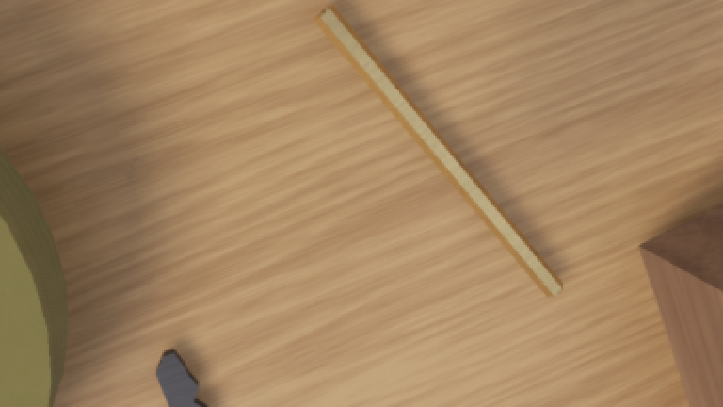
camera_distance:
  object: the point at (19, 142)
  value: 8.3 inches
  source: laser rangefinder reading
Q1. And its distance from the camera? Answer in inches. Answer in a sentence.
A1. No need to estimate: it's 8.3 inches.

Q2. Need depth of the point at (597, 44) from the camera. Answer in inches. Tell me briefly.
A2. Depth: 9.2 inches.

